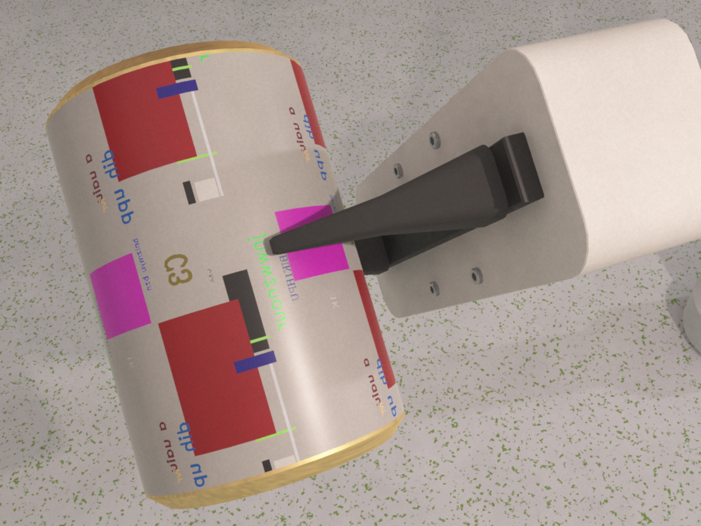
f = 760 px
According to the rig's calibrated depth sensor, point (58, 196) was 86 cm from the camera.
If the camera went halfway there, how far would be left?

43 cm

